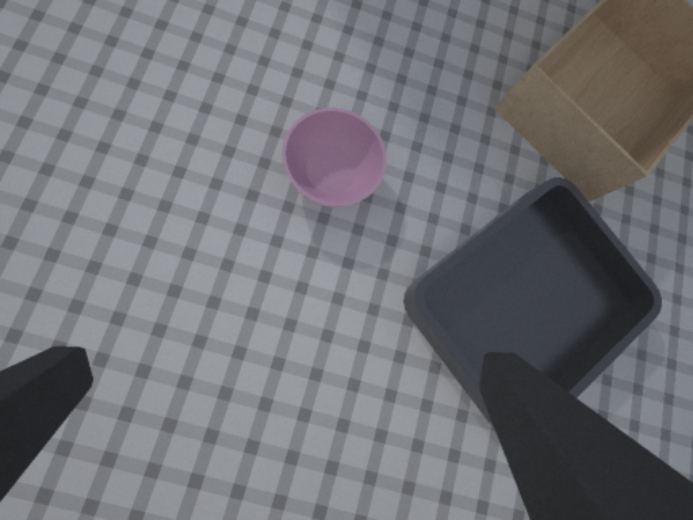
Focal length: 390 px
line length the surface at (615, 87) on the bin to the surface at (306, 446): 47.7 cm.
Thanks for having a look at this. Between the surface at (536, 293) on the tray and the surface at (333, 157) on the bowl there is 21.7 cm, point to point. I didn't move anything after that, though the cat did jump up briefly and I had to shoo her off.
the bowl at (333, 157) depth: 34 cm.
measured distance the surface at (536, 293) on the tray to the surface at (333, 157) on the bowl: 21.7 cm.
